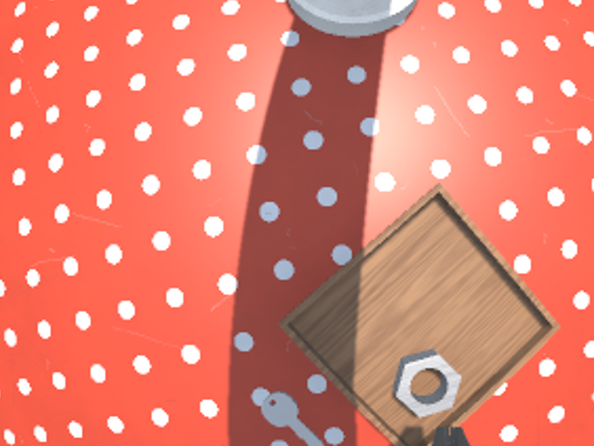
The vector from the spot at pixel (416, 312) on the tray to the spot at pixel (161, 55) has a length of 22 centimetres.
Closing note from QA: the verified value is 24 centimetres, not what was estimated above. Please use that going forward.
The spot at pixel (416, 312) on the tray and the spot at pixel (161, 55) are 24 centimetres apart.
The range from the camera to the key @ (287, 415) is 27 centimetres.
